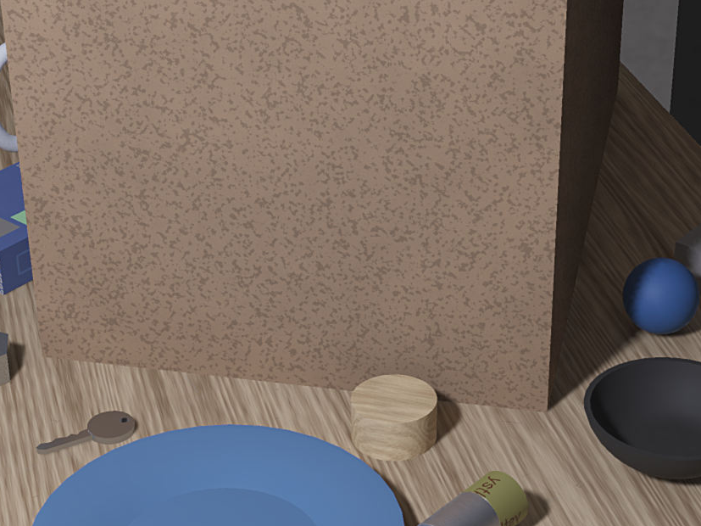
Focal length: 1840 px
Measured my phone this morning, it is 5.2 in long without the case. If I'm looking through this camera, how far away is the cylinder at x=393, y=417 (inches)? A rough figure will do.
34
